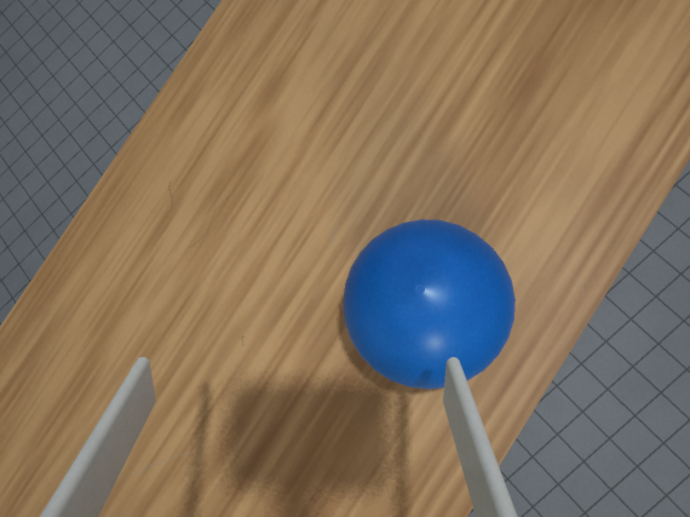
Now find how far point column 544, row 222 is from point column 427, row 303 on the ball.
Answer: 8 cm
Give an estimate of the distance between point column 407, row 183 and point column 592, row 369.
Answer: 9.9 cm
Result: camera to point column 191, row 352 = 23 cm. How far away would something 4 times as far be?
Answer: 92 cm
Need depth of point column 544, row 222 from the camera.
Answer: 21.2 cm
